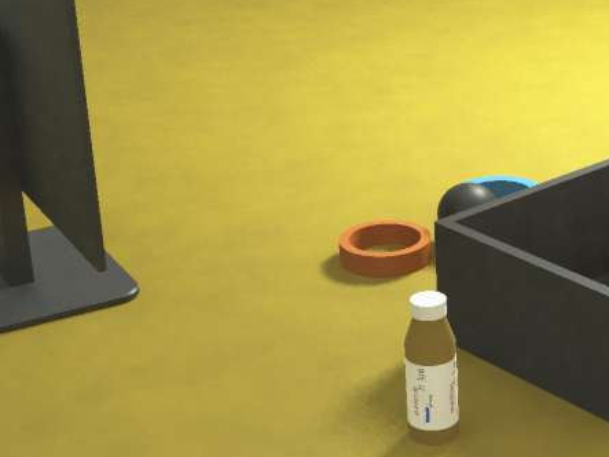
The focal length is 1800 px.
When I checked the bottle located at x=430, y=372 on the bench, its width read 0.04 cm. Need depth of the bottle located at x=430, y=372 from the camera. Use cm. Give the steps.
0.04 cm can't be right, so I'll go by the picture.
Physical size ≈ 4.1 cm
Opposite edges: (406, 369), (456, 367)
Size in pixels = √((456 - 406)² + (369 - 367)²) = 50 px
Depth = focal length × physical size / size in pixels = 1800 × 4.1 / 50 = 147.6 cm
